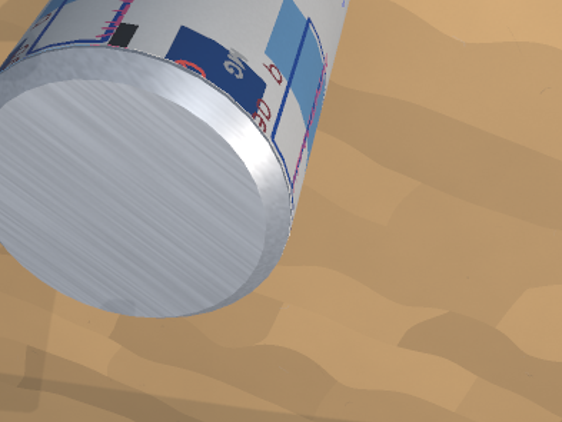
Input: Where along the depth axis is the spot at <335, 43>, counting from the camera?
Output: 23.6 cm
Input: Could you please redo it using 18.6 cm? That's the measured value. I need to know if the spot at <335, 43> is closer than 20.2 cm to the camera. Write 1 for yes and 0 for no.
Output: 1
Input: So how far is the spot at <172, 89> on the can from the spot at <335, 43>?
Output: 5.8 cm
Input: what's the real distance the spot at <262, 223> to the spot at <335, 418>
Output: 18.8 cm
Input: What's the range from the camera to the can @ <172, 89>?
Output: 13.5 cm
